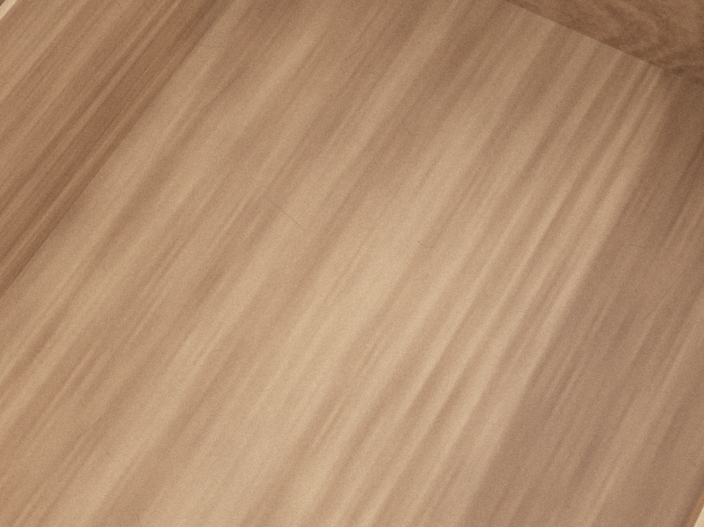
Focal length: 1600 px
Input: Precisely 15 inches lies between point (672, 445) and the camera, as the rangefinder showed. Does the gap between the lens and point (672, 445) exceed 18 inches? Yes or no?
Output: no
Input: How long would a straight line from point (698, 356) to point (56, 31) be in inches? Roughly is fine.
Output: It comes to 7 inches.
